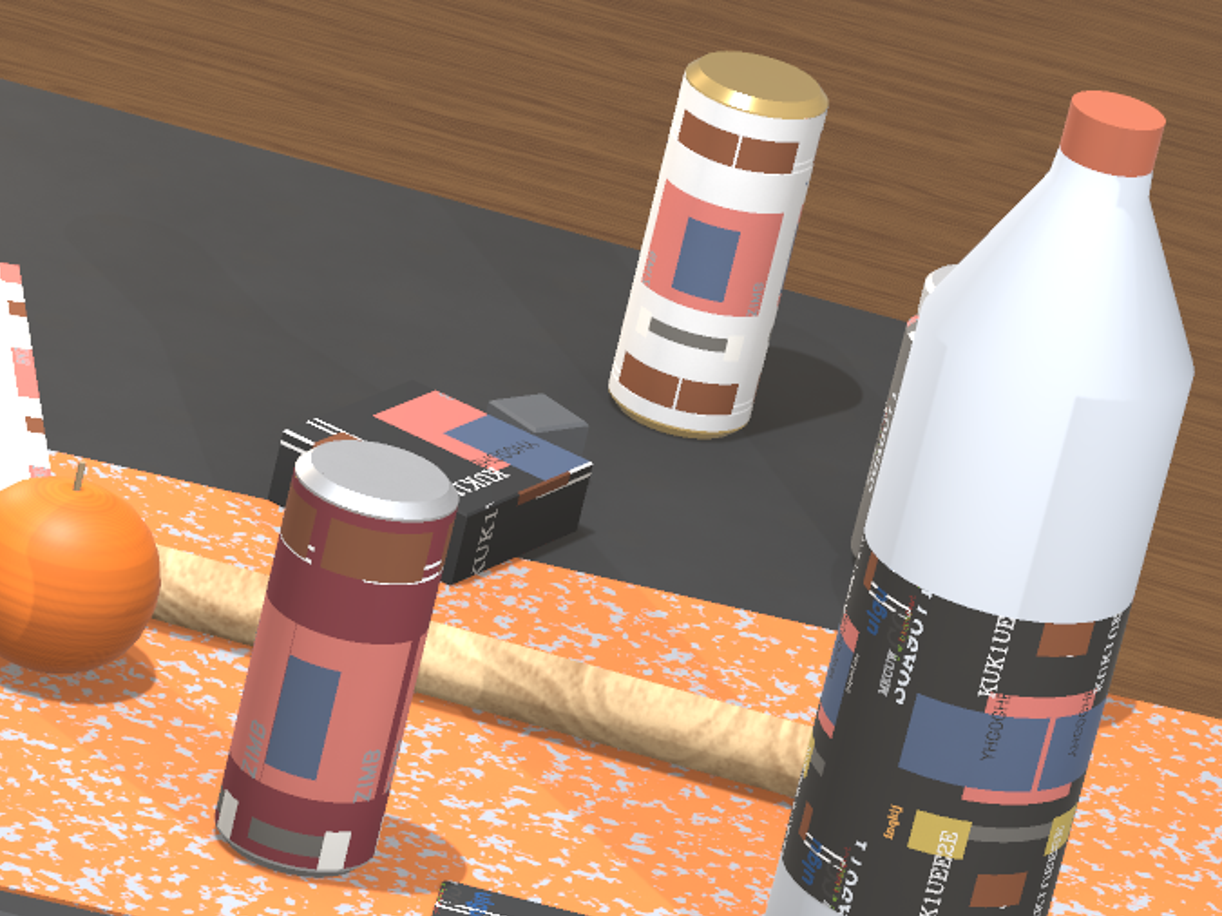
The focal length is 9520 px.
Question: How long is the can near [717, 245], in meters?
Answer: My estimate is 0.14 meters.

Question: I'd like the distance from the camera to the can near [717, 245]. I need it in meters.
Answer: Approximately 3.42 meters.

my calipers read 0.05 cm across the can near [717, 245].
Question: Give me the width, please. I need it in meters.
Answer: I think there's been a mix-up: it looks like 0.05 meters, not 0.05 cm.

